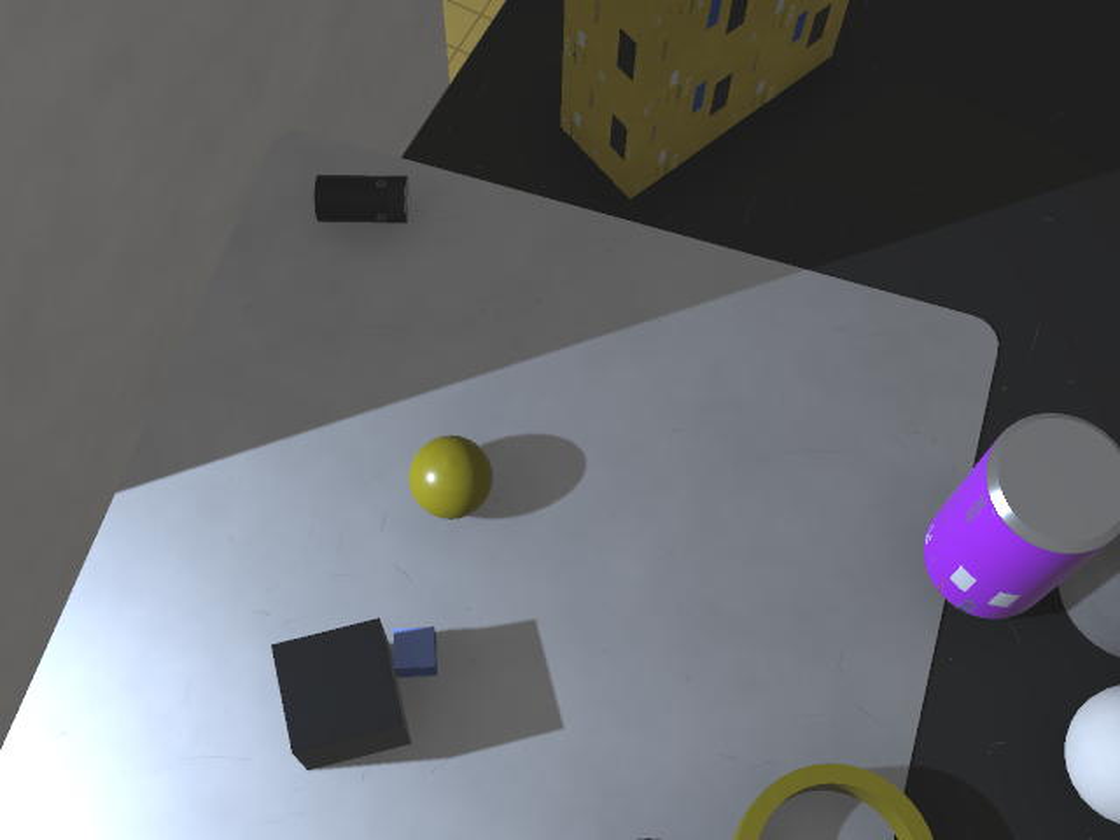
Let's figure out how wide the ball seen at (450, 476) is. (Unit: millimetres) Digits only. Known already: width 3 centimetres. 30
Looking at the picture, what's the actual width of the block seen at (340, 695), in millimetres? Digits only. 38
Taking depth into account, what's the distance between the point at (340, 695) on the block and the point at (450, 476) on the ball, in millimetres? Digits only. 88
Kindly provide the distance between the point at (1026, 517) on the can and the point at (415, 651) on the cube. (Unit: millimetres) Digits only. 214
